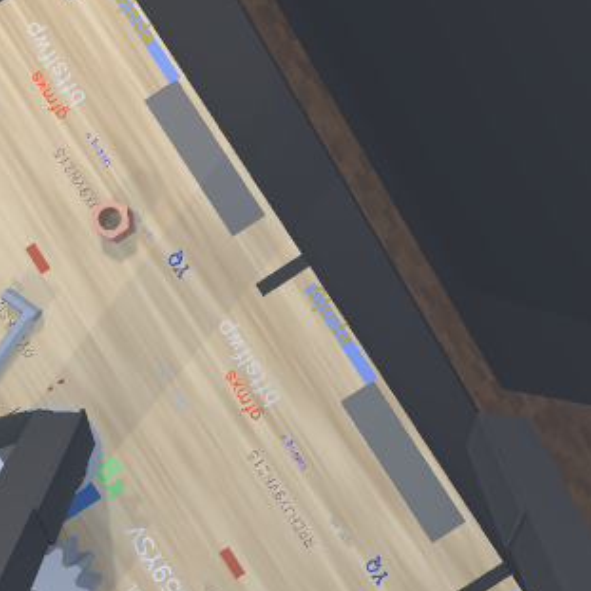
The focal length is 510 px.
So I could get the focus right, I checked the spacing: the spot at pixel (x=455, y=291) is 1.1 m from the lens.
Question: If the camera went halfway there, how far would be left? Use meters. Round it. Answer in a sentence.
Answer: It works out to 0.55 m.

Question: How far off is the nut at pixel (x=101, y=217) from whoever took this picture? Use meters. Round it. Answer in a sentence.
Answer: The depth is 0.23 m.

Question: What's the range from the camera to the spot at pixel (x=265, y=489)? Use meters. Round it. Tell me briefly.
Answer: Depth: 0.22 m.

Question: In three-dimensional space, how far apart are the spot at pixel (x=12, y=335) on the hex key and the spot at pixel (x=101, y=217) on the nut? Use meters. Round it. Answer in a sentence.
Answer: It comes to 0.07 m.

